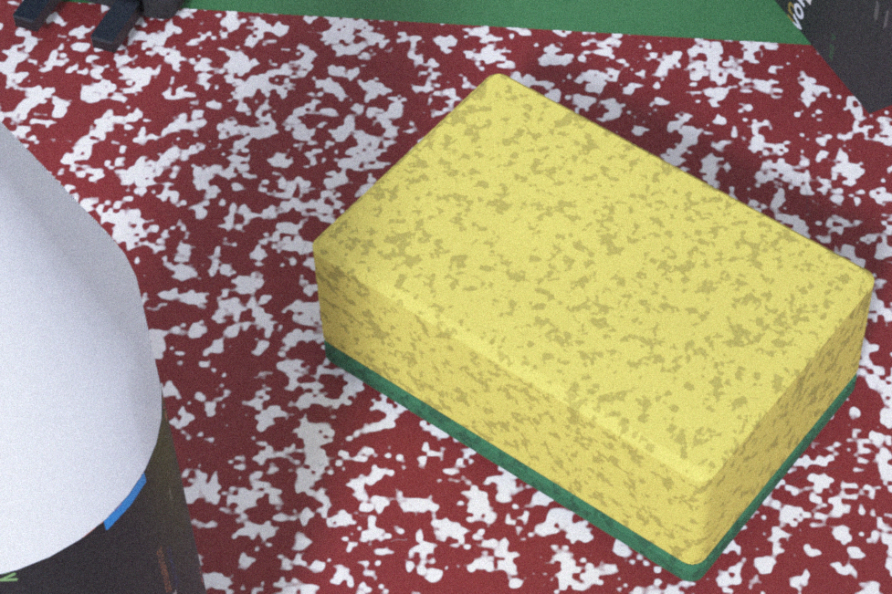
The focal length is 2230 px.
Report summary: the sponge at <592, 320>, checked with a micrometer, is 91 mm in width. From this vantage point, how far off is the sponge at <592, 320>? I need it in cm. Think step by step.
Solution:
Real span ≈ 9.1 cm, as given
Opposite edges: (492, 462), (675, 167)
Span in the image = √((675 − 492)² + (462 − 167)²) = 347 px
Depth = focal length × real span ÷ span in the image = 2230 × 9.1 ÷ 347 = 58.5 cm
